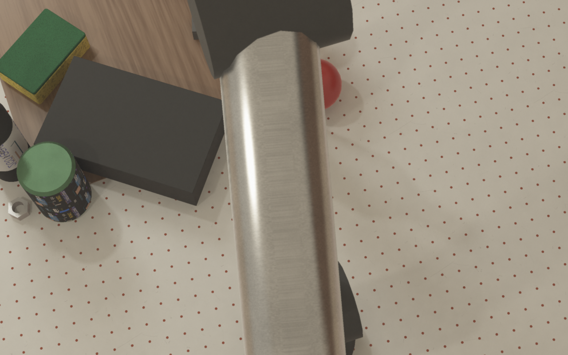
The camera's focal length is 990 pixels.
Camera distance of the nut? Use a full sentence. Seen from the camera, the nut lies at a depth of 1.33 m.
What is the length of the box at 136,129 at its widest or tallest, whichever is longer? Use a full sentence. Along its longest axis, the box at 136,129 measures 0.23 m.
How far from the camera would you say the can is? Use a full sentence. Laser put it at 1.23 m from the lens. In camera coordinates, the can has a depth of 1.23 m.
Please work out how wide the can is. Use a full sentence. The can measures 0.07 m across.
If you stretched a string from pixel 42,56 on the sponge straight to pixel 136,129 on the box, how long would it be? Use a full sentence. The distance from pixel 42,56 on the sponge to pixel 136,129 on the box is 0.18 m.
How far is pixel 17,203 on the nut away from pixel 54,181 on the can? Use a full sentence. The 3D distance between pixel 17,203 on the nut and pixel 54,181 on the can comes to 0.13 m.
